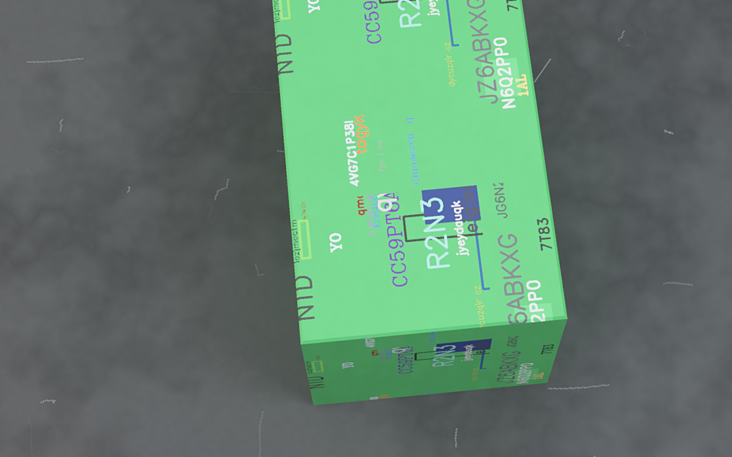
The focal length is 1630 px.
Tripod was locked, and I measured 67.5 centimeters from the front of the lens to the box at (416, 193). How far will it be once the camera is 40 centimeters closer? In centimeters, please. 27.5 centimeters.
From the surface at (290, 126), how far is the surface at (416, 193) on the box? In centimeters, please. Approx. 6.1 centimeters.
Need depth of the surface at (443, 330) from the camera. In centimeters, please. Approx. 65.5 centimeters.
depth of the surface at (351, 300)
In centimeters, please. Approx. 65.9 centimeters.
